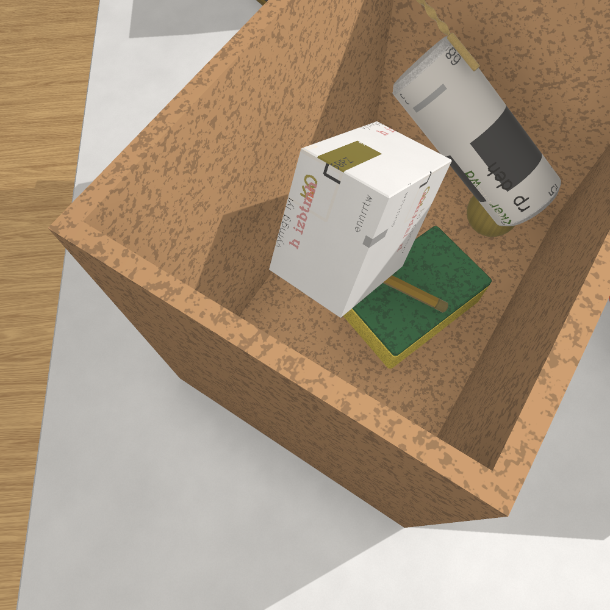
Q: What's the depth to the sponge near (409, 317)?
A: Roughly 385 millimeters.
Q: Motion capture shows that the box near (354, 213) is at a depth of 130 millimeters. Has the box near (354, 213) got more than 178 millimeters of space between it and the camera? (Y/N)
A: N.
